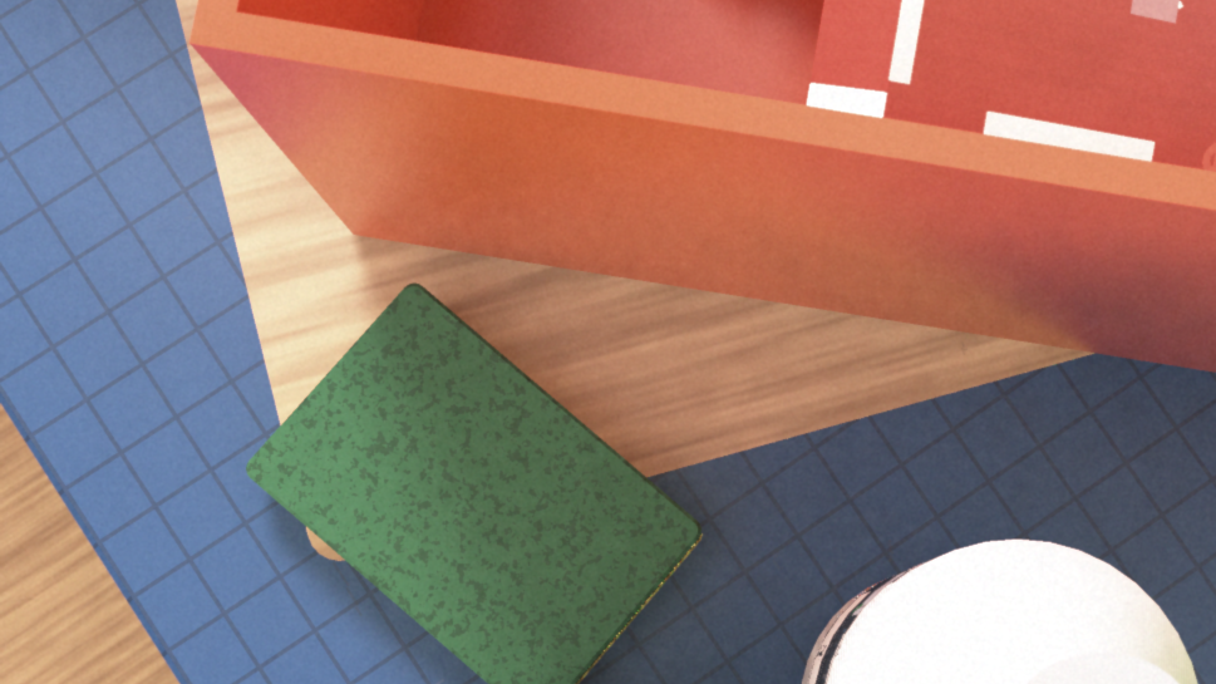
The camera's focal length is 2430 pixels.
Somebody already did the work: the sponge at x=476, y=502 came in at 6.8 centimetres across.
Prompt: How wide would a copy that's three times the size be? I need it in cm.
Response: 20.4

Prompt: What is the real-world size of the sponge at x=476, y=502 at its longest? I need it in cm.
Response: 10.6

